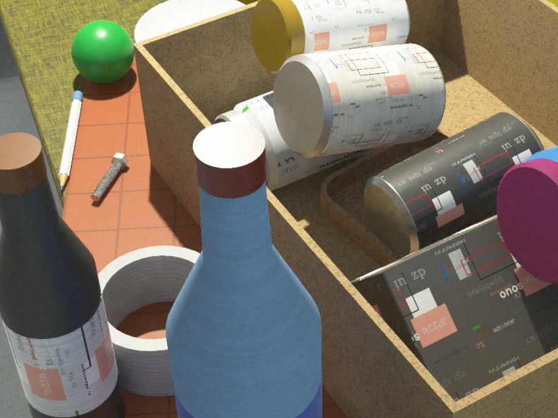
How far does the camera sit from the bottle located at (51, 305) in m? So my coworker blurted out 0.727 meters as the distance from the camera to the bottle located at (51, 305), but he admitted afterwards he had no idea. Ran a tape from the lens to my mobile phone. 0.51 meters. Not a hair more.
0.6 m.

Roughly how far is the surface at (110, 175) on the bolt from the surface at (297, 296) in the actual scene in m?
0.406 m.

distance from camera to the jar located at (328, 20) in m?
0.79 m.

